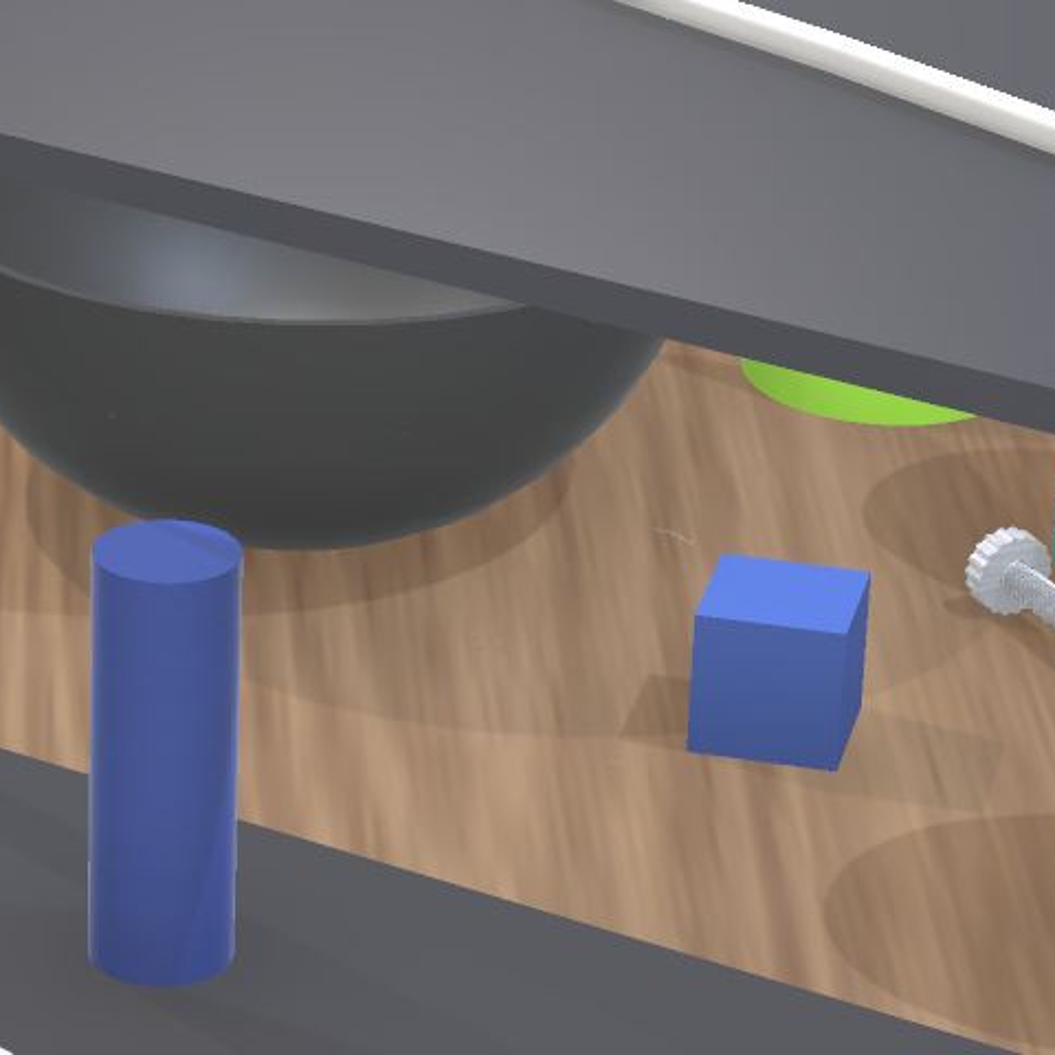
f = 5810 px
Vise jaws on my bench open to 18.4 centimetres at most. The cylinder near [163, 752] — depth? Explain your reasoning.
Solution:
True size ≈ 2.8 cm
Edge pixels: (91, 753), (236, 754)
Size in pixels = sqrt((236 - 91)^2 + (754 - 753)^2) = 145 px
Depth = focal length * true size / size in pixels = 5810 * 2.8 / 145 = 112.2 cm
